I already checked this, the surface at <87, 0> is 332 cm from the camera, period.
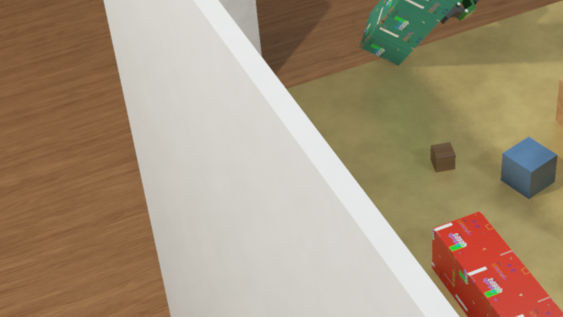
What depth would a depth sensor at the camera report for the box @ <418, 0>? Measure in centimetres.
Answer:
144 cm
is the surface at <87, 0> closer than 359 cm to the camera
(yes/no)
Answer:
Yes
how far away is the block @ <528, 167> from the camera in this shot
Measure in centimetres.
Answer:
134 cm
